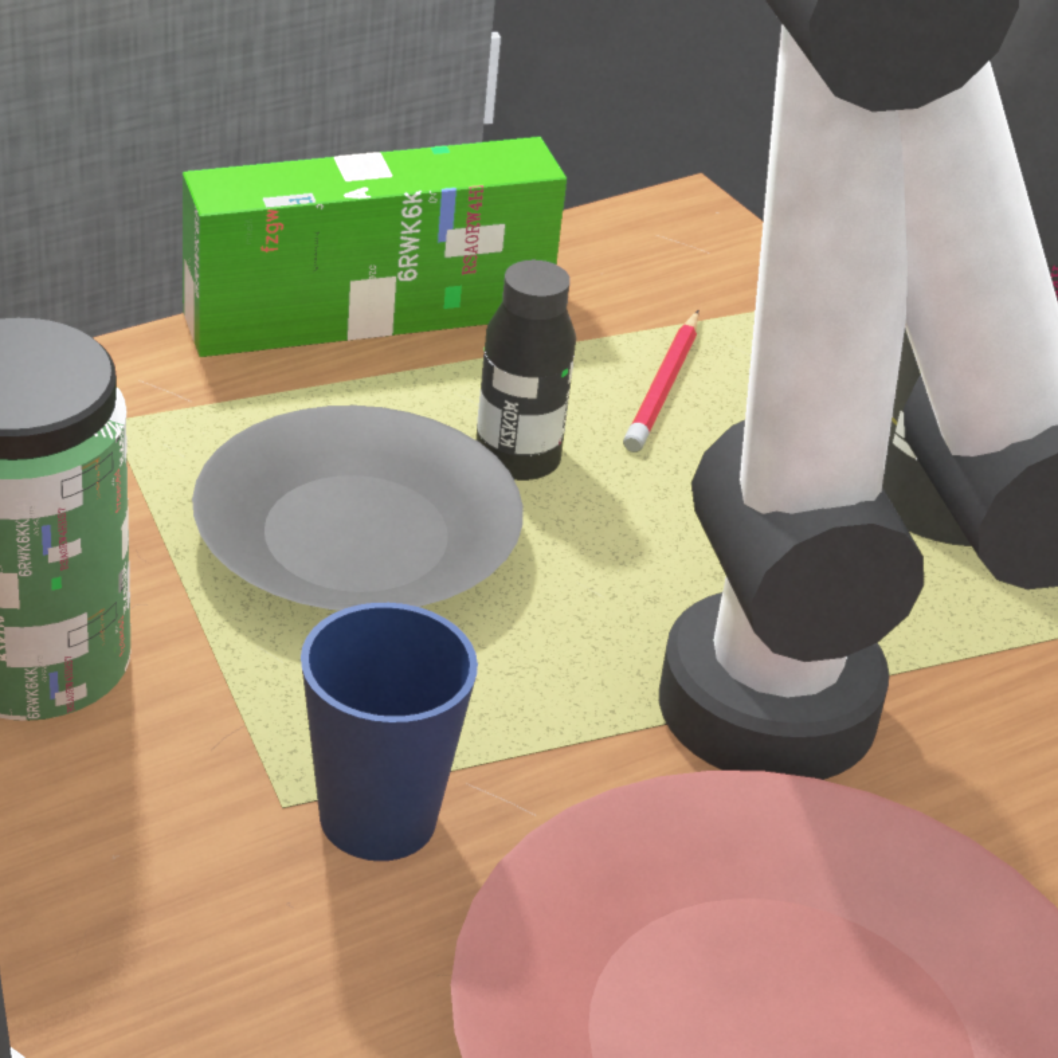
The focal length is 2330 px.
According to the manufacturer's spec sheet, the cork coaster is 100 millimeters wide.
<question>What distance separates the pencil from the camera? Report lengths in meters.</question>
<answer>1.165 m.</answer>
